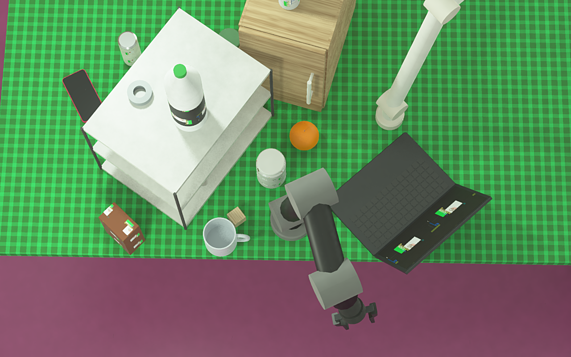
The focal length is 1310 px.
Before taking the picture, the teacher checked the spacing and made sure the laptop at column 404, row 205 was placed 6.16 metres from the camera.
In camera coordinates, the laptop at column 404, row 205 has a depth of 6.16 metres.
